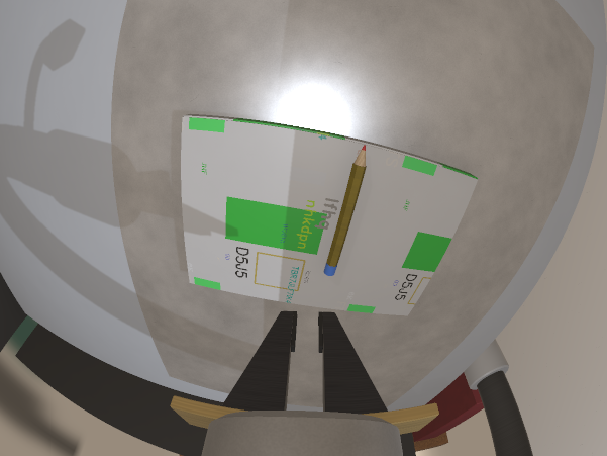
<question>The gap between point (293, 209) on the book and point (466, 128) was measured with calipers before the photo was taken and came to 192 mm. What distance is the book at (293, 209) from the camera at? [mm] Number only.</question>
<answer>228</answer>
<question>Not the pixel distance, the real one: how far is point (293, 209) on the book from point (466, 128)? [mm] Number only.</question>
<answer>192</answer>
